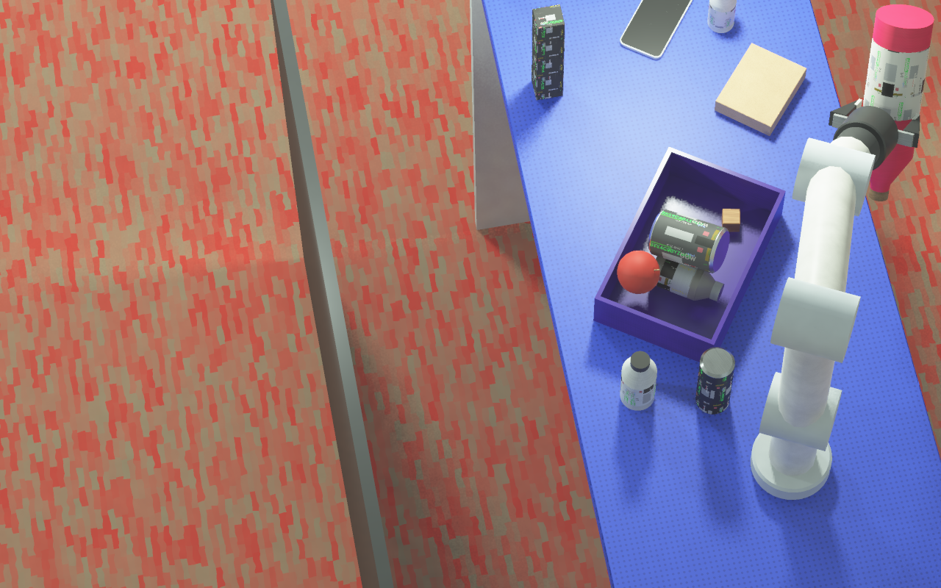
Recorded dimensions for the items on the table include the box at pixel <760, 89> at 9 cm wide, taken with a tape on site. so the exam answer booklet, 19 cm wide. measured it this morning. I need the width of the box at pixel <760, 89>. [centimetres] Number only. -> 9
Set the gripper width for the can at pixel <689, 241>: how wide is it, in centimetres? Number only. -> 6
